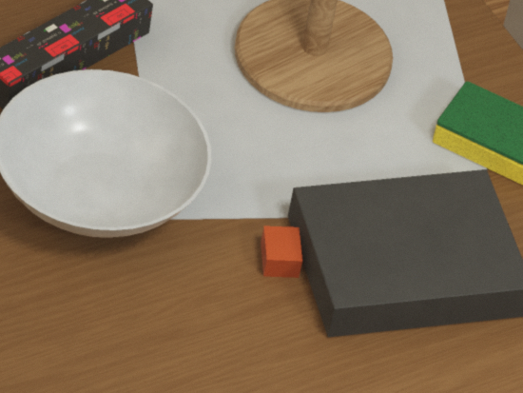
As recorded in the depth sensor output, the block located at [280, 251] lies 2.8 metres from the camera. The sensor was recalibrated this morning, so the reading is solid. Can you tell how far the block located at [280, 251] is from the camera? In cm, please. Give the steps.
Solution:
Distance = 280.0 cm (given)
So the depth is 280.0 cm.
